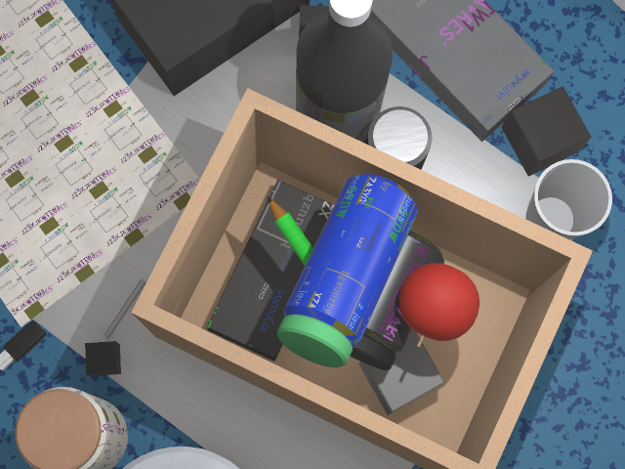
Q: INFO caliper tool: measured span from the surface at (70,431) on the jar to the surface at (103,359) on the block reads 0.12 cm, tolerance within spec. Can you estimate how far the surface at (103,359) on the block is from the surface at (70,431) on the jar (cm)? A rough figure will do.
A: That 0.12 cm doesn't fit this picture. I'd estimate 14 cm.
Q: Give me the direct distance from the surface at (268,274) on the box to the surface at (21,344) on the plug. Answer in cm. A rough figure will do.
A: 23 cm
